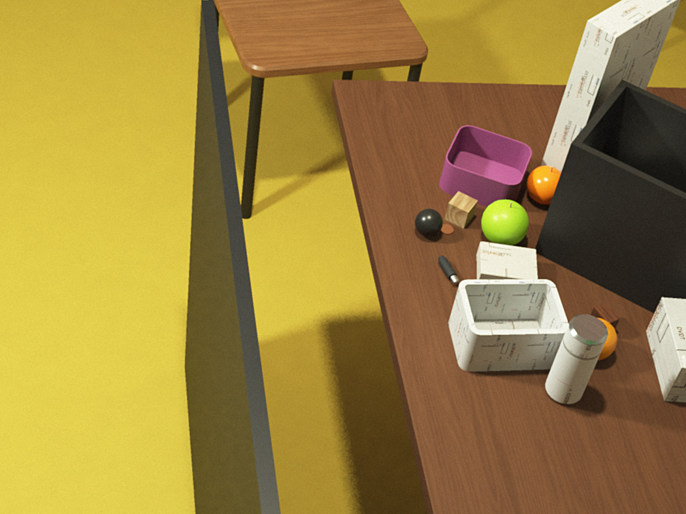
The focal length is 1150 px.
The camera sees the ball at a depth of 1.73m.
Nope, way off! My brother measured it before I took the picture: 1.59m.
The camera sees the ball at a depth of 1.59m.
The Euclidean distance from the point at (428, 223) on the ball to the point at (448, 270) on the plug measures 0.08m.
